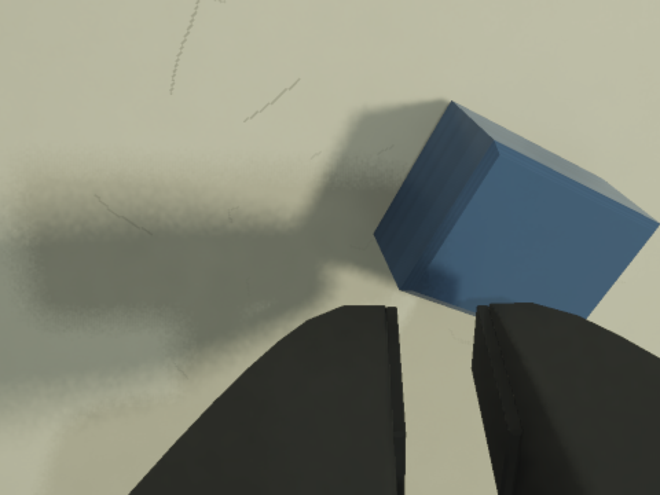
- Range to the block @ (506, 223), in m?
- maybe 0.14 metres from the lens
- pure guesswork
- roughly 0.1 metres
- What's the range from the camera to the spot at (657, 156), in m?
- roughly 0.13 metres
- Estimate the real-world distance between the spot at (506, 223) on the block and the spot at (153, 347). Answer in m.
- roughly 0.08 metres
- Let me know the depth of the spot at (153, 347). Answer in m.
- roughly 0.13 metres
